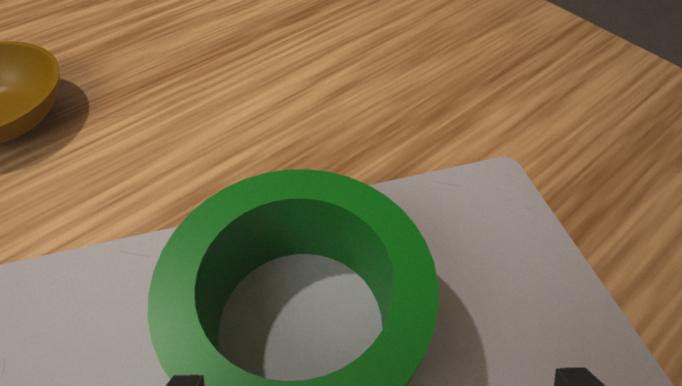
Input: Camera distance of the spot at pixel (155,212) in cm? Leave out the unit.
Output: 25
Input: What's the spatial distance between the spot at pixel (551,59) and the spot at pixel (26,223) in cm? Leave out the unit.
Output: 36.1
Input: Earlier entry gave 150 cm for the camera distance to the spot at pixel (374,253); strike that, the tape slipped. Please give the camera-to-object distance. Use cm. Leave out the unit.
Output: 20
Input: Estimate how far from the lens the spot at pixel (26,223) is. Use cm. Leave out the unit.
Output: 24.4
